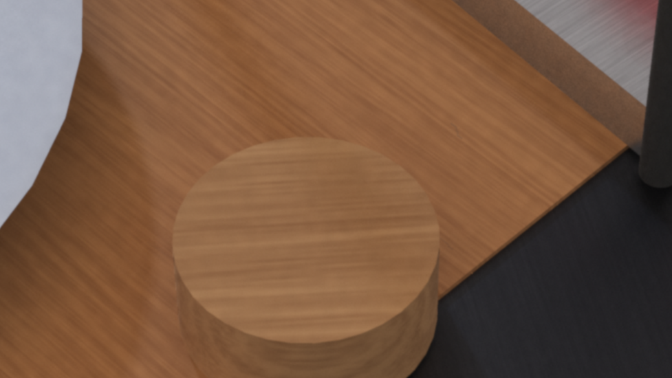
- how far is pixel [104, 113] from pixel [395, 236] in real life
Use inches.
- 3.2 inches.
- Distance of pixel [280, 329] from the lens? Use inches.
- 19.2 inches.
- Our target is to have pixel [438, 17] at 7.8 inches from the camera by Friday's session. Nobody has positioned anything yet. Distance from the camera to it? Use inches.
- 22.4 inches.
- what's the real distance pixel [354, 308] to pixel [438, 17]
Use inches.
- 3.9 inches.
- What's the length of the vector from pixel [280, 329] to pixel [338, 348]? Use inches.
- 0.4 inches.
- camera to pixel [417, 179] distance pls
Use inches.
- 21.3 inches.
